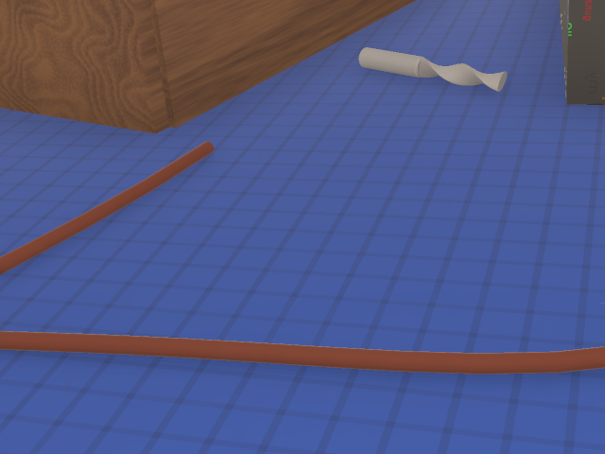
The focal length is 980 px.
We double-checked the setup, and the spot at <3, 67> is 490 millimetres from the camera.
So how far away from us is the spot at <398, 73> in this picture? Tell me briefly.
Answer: 488 millimetres.
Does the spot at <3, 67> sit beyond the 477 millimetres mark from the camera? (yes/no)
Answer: Yes
